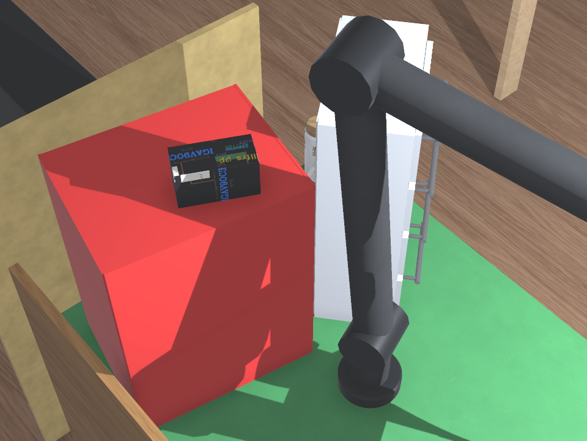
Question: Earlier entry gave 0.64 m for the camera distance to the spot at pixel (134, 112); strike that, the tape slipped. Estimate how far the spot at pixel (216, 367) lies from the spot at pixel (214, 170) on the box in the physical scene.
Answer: 0.45 m.

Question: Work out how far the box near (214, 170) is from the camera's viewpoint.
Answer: 1.43 m.

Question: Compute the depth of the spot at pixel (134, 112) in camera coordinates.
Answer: 2.19 m.

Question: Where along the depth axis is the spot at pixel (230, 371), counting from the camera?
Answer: 1.76 m.

